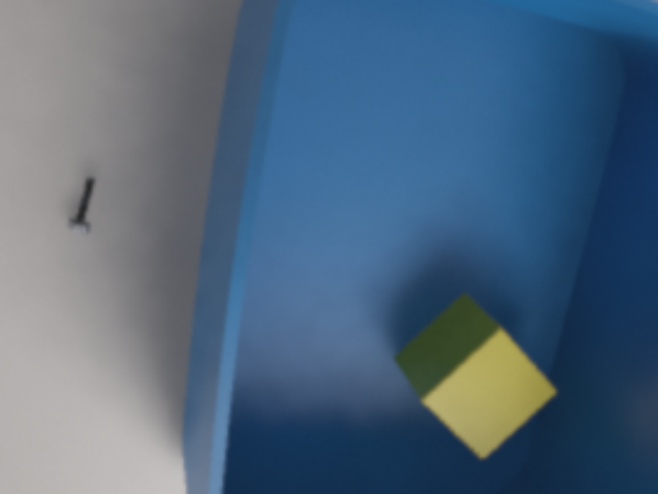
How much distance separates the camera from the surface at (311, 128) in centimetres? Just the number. 24.6
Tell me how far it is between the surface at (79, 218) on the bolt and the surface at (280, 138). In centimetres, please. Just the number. 6.5
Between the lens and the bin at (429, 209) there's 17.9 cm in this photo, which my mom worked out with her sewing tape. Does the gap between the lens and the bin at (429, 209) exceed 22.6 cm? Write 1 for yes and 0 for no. 0
